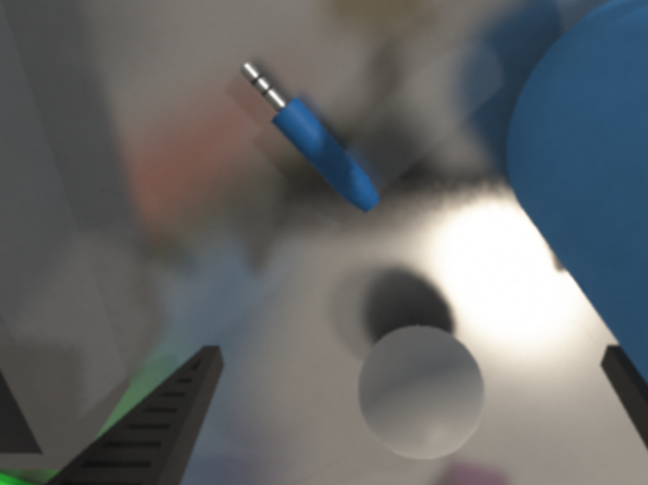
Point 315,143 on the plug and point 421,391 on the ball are 7.3 cm apart.
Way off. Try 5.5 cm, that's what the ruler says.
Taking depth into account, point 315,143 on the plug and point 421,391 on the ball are 5.5 cm apart.
